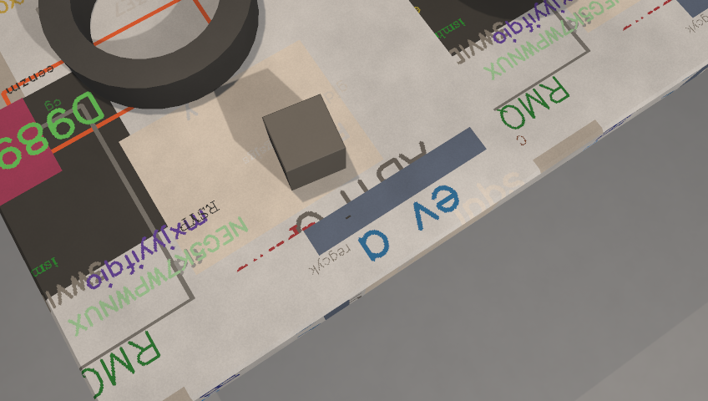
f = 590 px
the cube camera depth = 272 millimetres
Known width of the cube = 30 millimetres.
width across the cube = 30 millimetres
